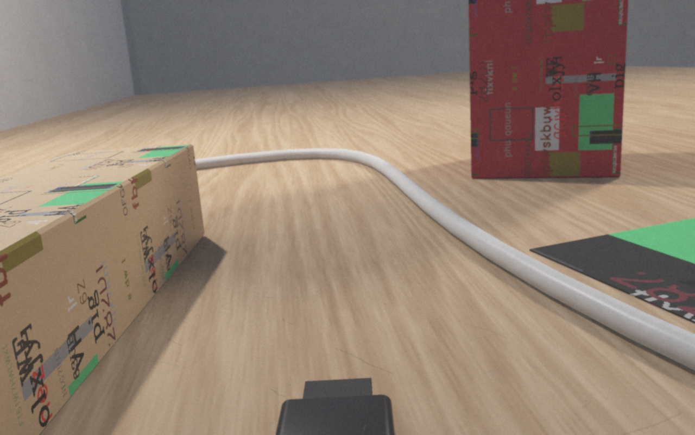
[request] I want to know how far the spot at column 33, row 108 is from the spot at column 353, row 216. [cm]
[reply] Around 79 cm
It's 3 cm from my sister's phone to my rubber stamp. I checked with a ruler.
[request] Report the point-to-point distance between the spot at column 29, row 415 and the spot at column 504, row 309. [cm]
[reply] Around 11 cm
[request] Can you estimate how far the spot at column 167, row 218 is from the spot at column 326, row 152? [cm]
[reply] Around 21.4 cm
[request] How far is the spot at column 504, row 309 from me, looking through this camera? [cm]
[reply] Around 16.2 cm
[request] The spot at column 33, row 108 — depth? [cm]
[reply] Around 89.6 cm
